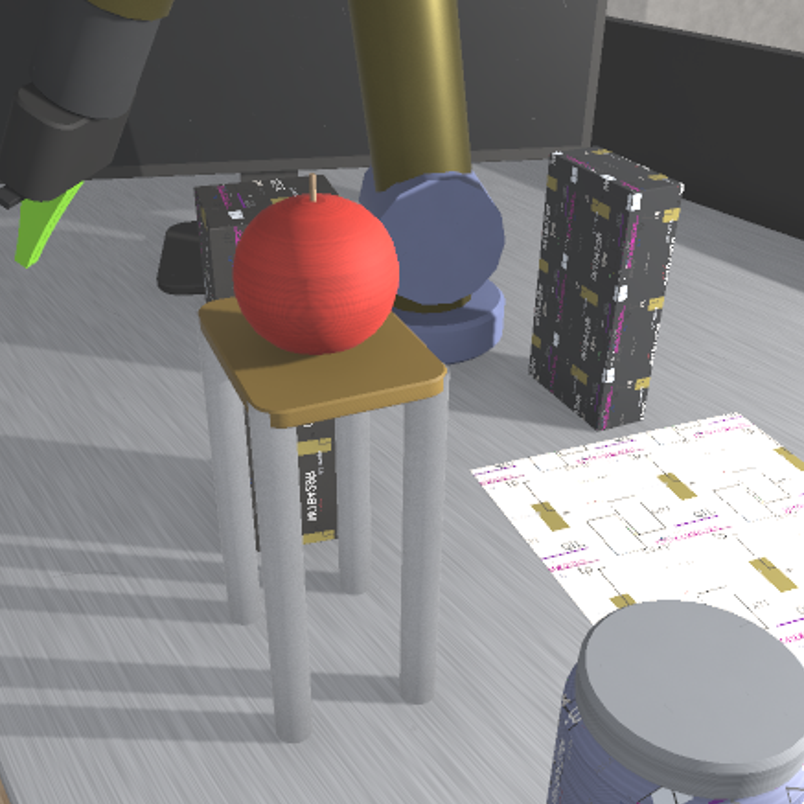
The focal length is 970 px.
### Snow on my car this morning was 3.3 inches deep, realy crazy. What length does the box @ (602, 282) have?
Approx. 6.9 inches

